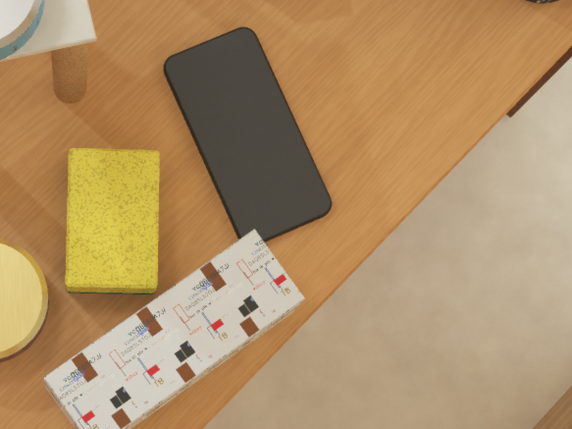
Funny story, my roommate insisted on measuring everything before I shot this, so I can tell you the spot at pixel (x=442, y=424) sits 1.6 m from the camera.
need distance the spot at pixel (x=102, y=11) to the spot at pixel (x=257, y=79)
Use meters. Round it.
Approx. 0.1 m.
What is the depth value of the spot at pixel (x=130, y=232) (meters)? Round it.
Approx. 1 m.
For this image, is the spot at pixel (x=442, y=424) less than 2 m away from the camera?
Yep.
